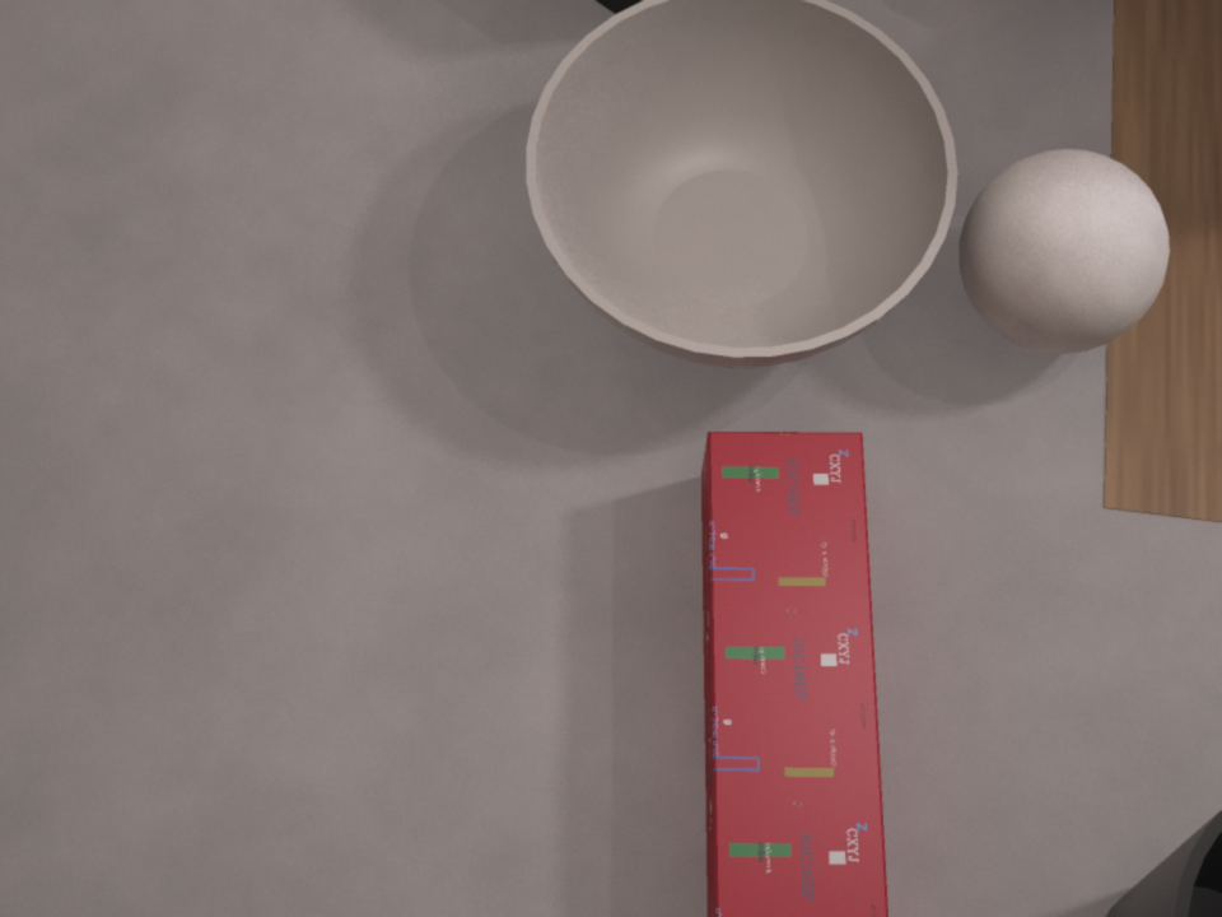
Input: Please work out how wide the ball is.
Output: It measures about 6.1 cm.
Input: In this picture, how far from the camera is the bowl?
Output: Close to 53.4 cm.
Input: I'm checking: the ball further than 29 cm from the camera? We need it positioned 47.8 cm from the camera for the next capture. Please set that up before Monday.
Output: Yes
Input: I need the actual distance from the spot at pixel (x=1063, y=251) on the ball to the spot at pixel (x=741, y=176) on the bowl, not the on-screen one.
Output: The distance is about 11.9 cm.
